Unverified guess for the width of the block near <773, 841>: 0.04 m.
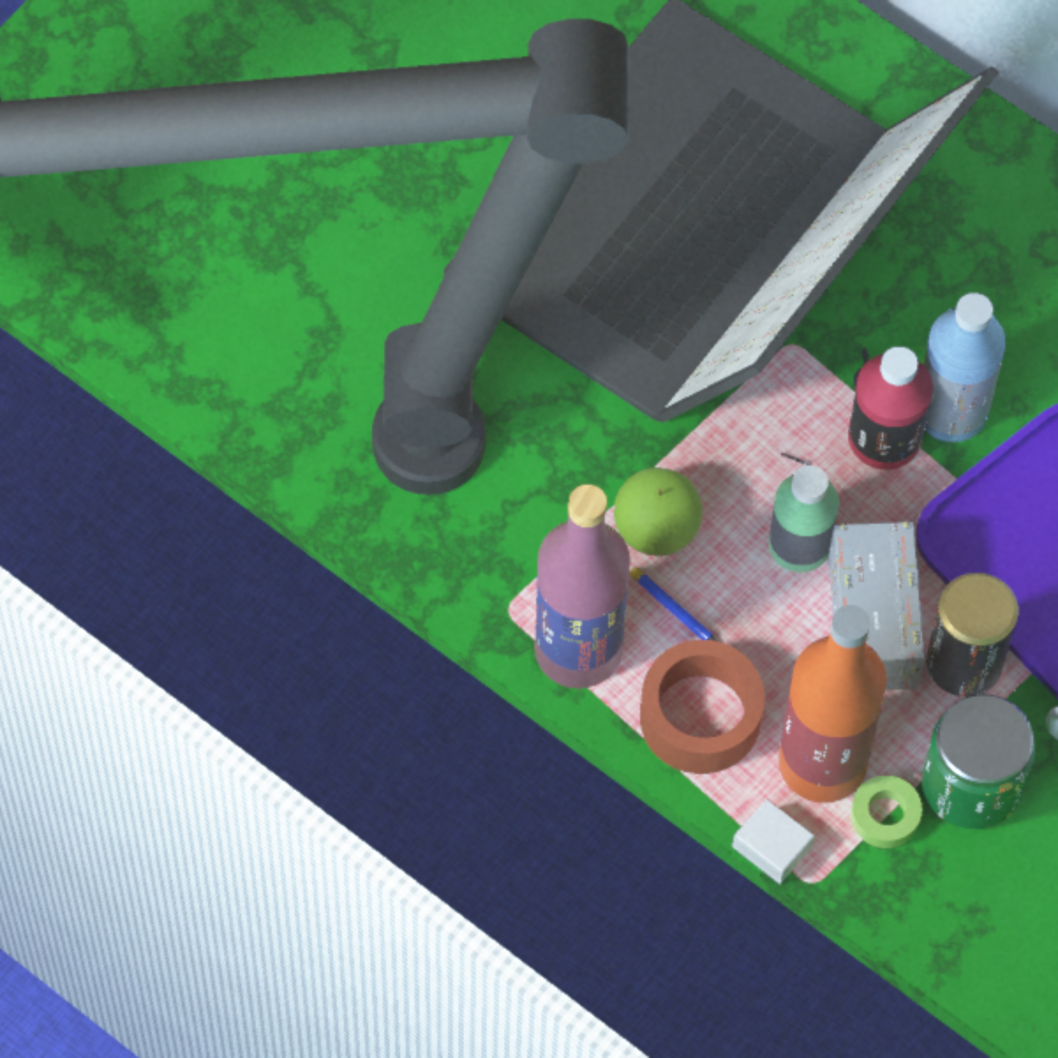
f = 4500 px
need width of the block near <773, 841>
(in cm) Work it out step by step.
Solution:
Distance ≈ 376.8 cm
Opposite edges: (748, 821), (799, 861)
Span in pixels = √((799 − 748)² + (861 − 821)²) = 65 px
True span = distance × span in pixels ÷ focal length = 376.8 × 65 ÷ 4500 = 5.4 cm
